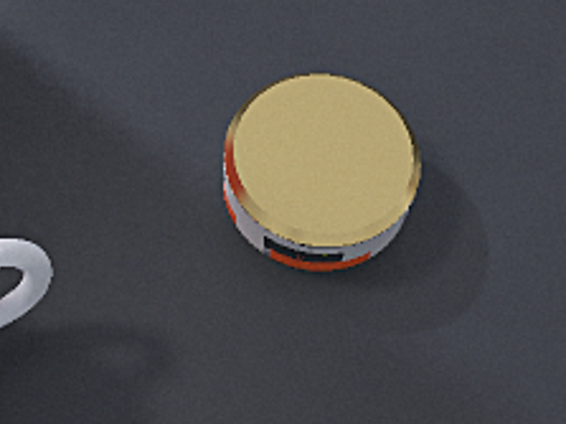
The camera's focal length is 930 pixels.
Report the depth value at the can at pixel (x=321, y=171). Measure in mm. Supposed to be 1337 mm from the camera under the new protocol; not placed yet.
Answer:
392 mm.
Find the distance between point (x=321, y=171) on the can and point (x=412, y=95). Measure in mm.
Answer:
87 mm
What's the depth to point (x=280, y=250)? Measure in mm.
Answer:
Roughly 395 mm from the viewpoint.
